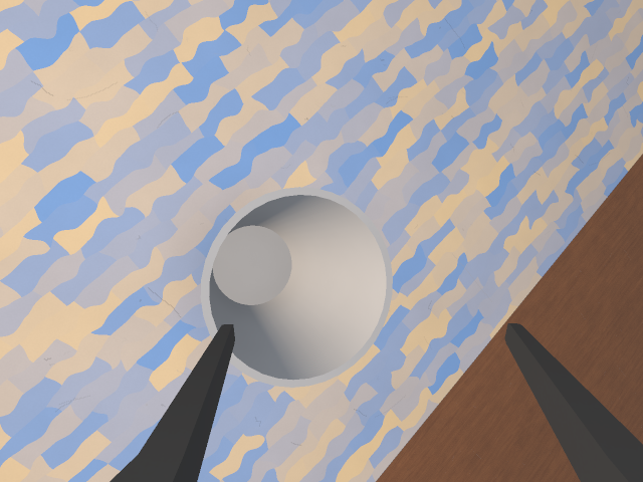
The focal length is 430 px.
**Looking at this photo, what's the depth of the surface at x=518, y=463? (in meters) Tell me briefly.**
The depth is 1.429 m.

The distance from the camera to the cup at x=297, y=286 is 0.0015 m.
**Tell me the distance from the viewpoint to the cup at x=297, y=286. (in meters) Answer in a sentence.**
It looks closer to 0.255 m, so I'd double-check that 0.0015 m.

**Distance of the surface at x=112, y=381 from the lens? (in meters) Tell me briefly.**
Roughly 0.241 m from the viewpoint.

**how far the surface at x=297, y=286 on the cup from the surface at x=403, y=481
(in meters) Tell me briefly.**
1.257 m or so.

